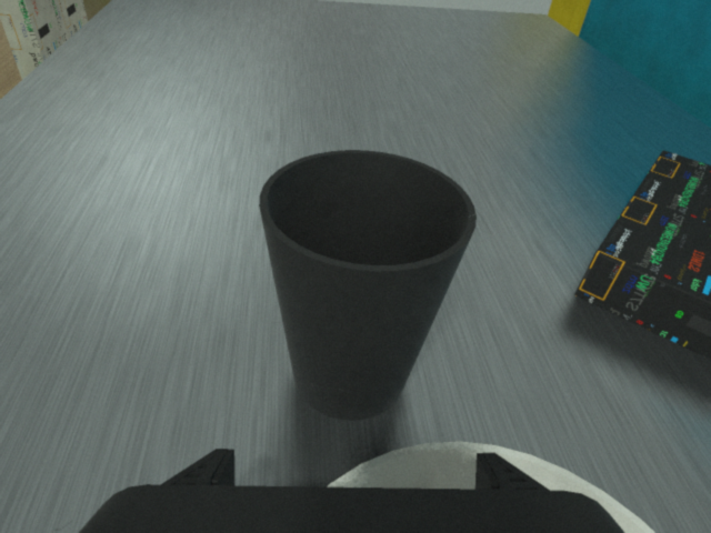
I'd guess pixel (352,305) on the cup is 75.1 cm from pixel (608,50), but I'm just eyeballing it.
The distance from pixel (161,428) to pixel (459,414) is 14.7 cm.
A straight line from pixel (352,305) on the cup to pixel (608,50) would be 95.1 cm long.
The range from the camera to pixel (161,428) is 23.6 cm.
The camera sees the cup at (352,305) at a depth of 18.1 cm.
